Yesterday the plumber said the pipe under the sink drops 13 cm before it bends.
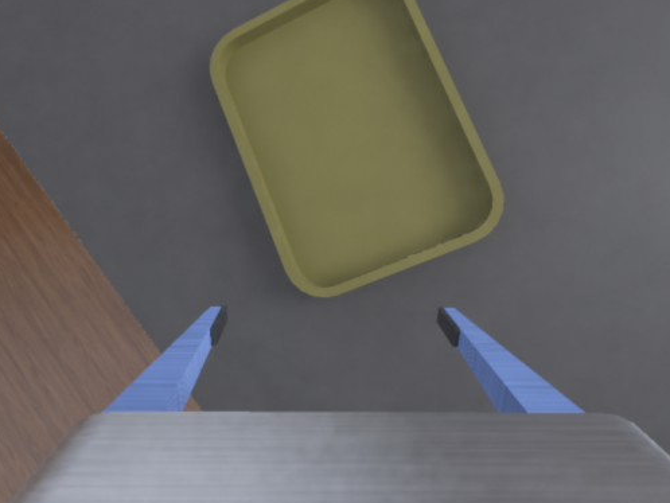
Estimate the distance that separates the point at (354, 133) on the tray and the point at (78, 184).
approx. 23.1 cm
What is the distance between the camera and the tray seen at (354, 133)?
approx. 26.1 cm
